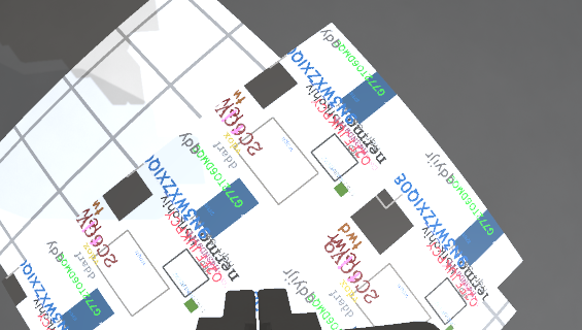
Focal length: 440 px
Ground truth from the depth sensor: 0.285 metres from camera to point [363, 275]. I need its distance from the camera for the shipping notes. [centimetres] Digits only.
28.5
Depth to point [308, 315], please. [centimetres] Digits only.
13.1
